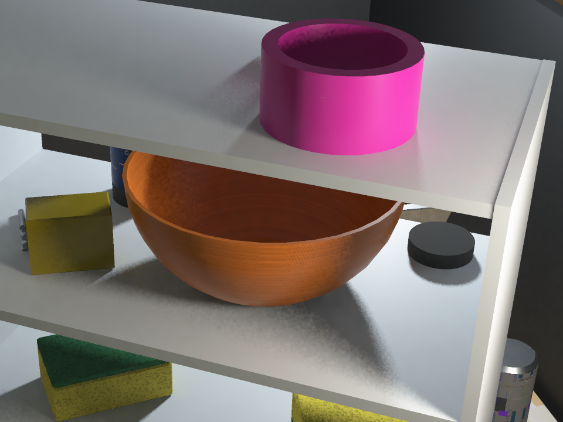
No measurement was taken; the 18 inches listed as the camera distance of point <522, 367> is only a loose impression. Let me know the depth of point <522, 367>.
37.2 inches
